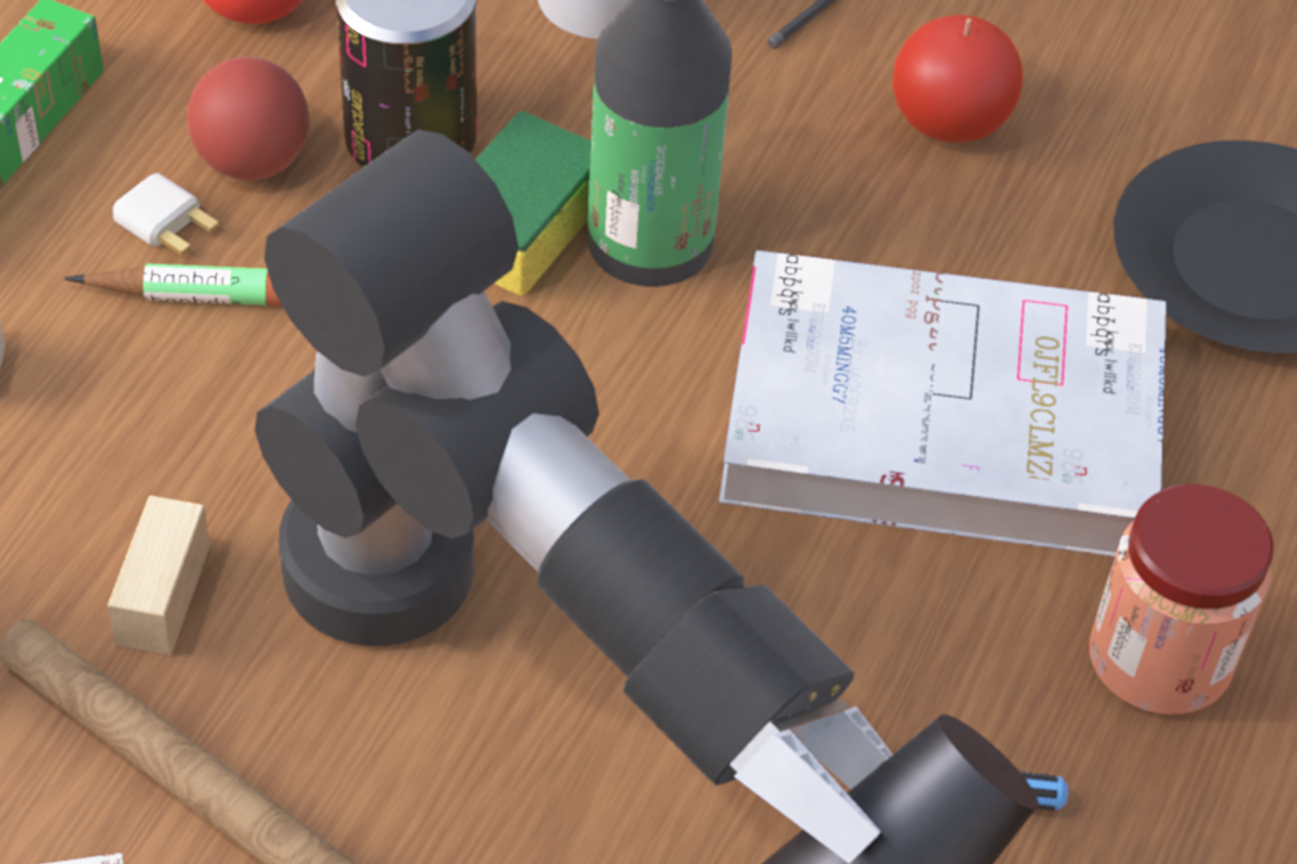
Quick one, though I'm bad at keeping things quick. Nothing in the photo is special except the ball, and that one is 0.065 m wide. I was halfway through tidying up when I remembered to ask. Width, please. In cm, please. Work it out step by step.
Real size = 6.5 cm, as given
Answer: 6.5 cm
